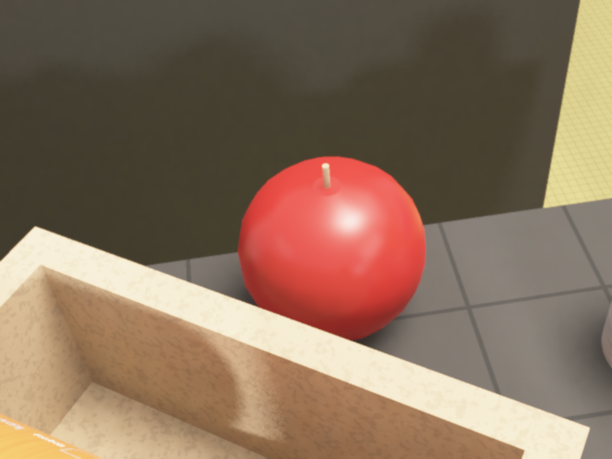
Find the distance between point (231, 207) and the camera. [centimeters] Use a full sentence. The camera sees point (231, 207) at a depth of 78.9 cm.
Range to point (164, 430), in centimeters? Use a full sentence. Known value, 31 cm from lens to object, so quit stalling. Point (164, 430) has a depth from the camera of 31 cm.
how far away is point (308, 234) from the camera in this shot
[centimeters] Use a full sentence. Point (308, 234) has a depth from the camera of 29.3 cm.
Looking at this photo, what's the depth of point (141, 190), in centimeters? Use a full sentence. Point (141, 190) has a depth from the camera of 72.2 cm.
